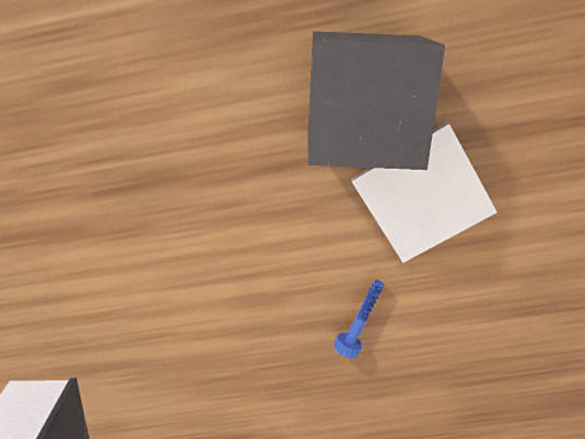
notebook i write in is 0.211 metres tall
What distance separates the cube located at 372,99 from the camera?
0.199 metres

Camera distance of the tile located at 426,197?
0.259 metres

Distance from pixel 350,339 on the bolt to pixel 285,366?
0.045 metres

